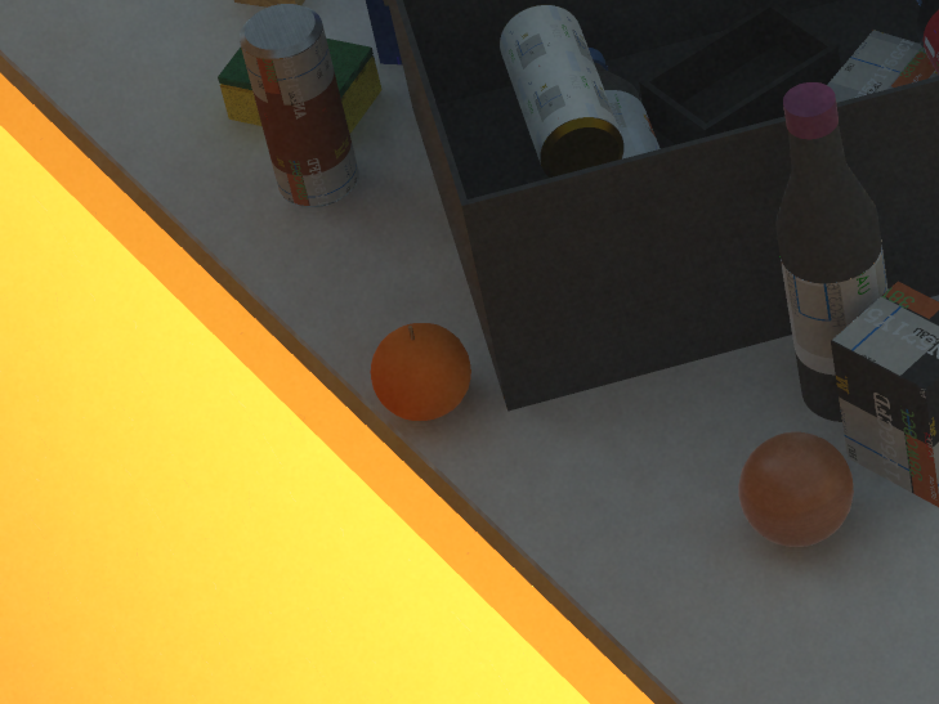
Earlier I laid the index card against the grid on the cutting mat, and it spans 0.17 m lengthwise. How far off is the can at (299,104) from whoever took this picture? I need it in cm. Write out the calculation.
True span ≈ 13.9 cm
Endpoints: (274, 5), (324, 205)
Span in the image = √((324 - 274)² + (205 - 5)²) = 206 px
Focal length ≈ 4140 px
Distance from the camera = focal length × true span / span in the image = 4140 × 13.9 / 206 = 279.3 cm
